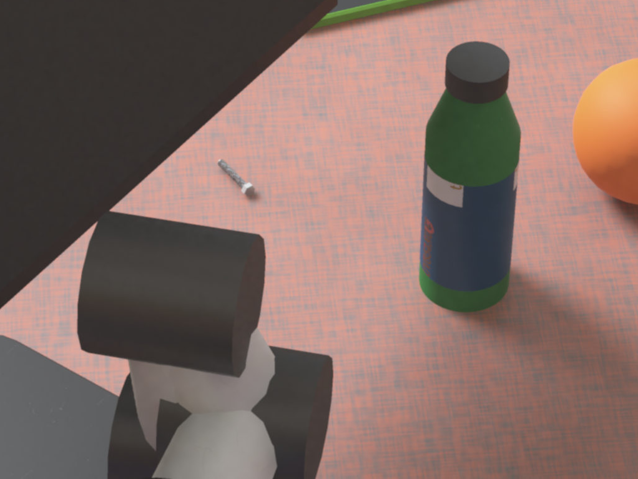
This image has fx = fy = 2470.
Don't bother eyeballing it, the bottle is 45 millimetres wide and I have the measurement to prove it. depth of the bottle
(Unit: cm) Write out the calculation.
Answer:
True span ≈ 4.5 cm (as stated)
Edges: (423, 173), (517, 180)
Span in the image = √((517 - 423)² + (180 - 173)²) = 94 px
Distance = focal length · true span / span in the image = 2470 · 4.5 / 94 = 118.2 cm
